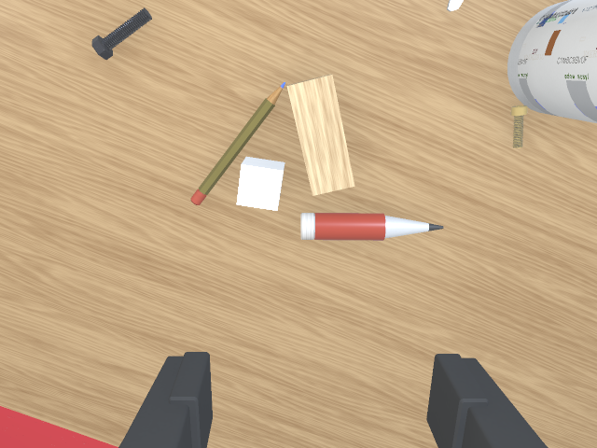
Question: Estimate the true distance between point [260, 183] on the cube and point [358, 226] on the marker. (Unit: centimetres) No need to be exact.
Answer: 7

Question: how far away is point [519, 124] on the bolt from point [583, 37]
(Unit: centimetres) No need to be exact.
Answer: 9

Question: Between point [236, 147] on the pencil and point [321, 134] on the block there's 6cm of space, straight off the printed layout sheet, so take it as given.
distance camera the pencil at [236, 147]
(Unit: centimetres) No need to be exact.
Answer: 31

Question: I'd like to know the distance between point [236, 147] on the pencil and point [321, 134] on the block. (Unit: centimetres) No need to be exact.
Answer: 6

